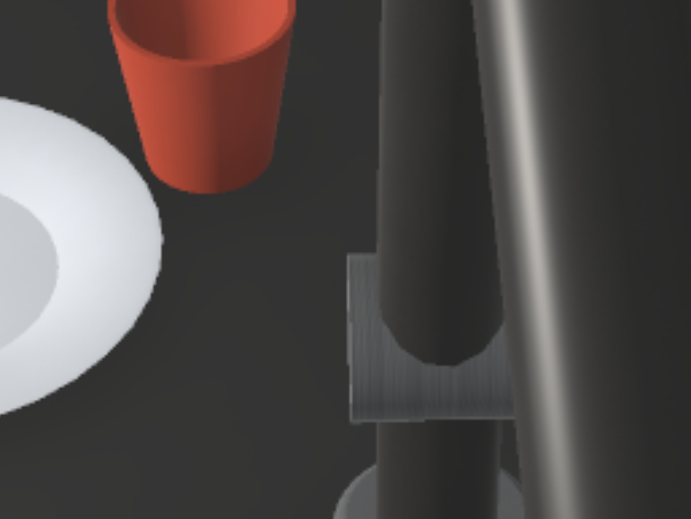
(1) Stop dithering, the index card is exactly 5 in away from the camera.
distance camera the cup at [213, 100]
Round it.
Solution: Around 42 in.
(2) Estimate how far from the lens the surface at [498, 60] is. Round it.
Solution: The camera is 19 in from the surface at [498, 60].
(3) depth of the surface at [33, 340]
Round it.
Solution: Depth: 41 in.
